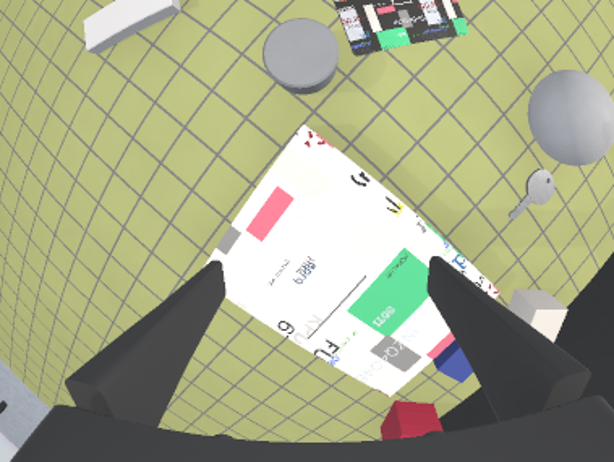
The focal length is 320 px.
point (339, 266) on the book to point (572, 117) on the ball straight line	17 centimeters
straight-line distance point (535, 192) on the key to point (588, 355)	47 centimeters
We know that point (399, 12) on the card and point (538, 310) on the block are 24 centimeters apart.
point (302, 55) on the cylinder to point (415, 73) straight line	8 centimeters
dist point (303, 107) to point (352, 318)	15 centimeters
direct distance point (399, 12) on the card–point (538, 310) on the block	24 centimeters
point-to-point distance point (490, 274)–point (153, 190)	27 centimeters
